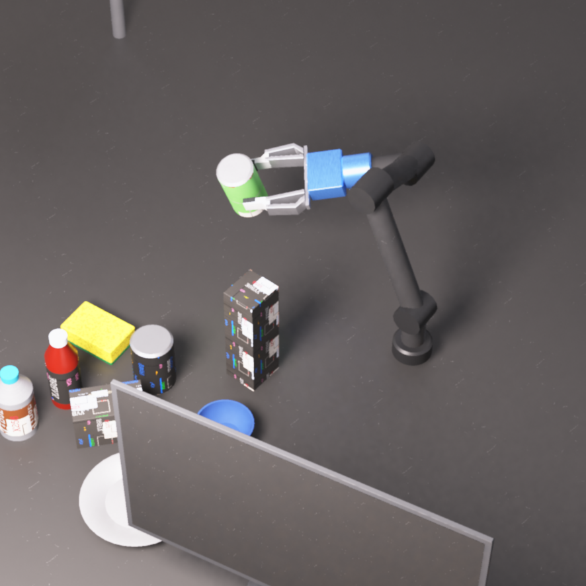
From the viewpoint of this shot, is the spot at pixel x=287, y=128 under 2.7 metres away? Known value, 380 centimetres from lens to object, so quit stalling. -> No.
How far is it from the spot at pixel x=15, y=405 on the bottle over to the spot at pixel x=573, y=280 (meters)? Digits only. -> 1.19
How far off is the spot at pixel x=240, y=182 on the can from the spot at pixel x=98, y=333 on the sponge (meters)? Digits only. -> 0.42
